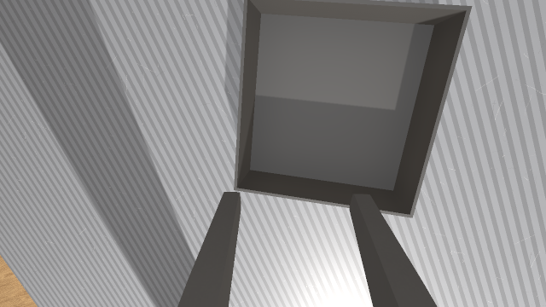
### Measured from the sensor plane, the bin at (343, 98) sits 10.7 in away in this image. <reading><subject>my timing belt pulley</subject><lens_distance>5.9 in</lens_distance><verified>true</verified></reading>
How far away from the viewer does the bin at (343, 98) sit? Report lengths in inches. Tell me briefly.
The answer is 10.7 in.

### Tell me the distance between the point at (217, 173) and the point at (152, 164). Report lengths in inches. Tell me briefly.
I get 3.5 in.

